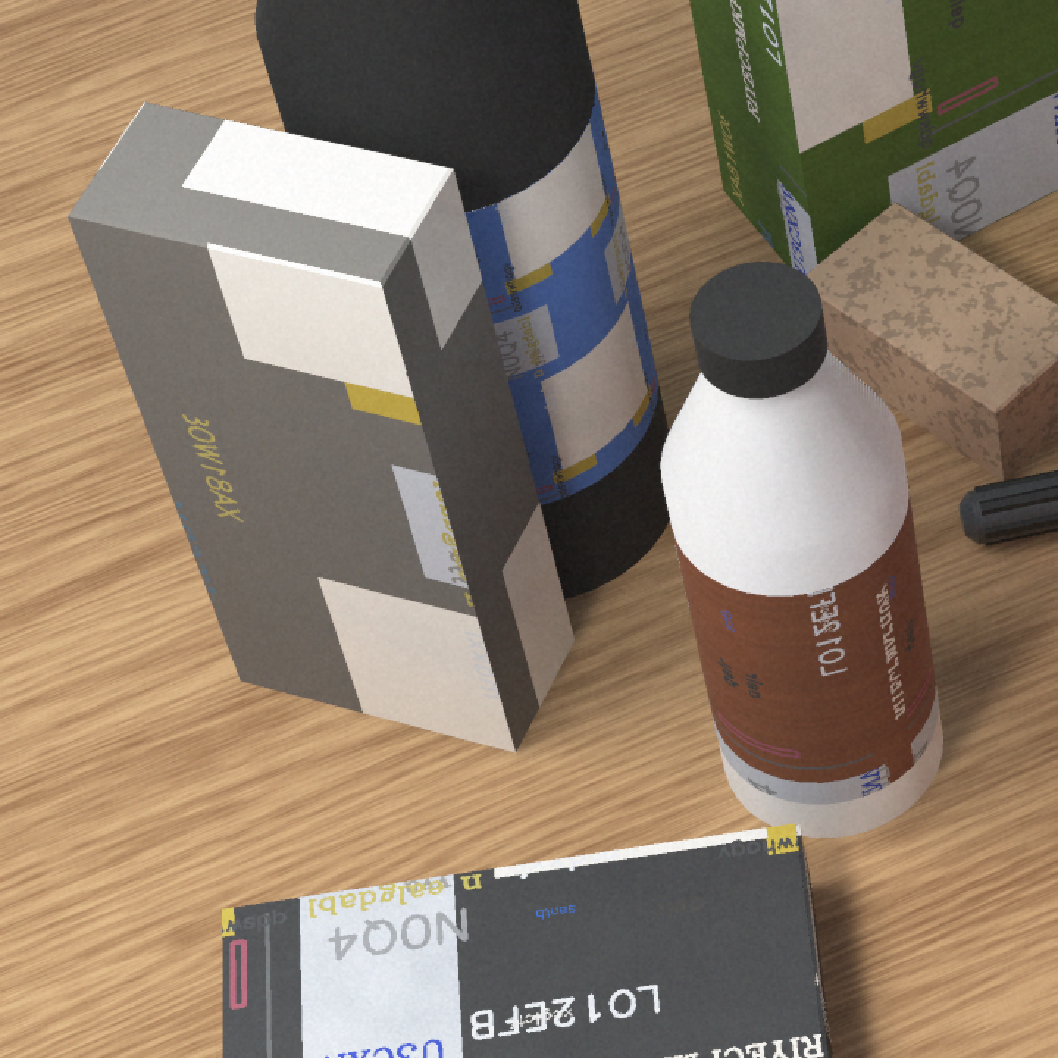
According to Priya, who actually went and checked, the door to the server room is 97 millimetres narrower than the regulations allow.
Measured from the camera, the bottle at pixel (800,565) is 895 millimetres away.
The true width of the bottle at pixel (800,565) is 56 millimetres.
